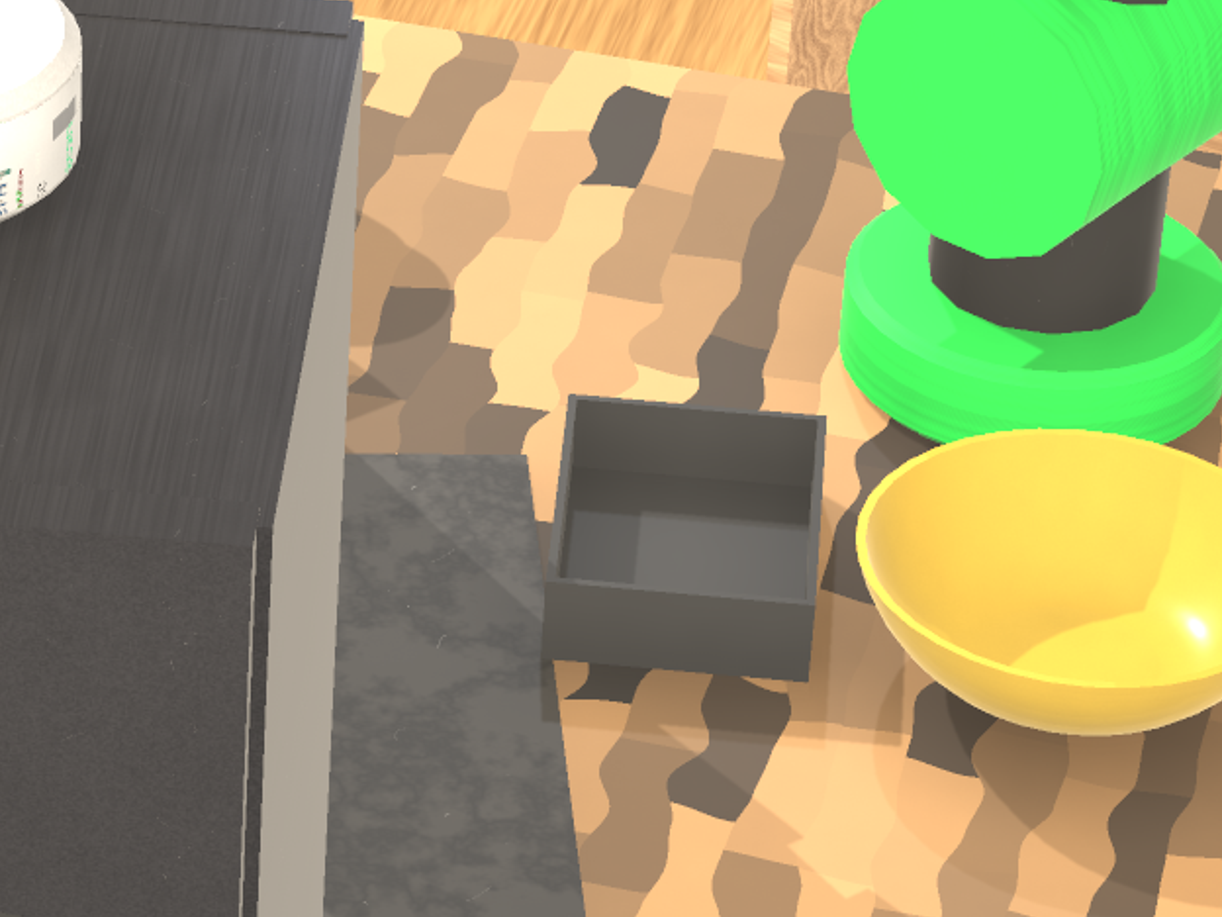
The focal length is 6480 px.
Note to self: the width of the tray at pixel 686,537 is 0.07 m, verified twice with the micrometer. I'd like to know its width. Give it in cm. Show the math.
True size ≈ 7.0 cm (as stated)
There's nothing to calculate: the width is 7.0 cm.
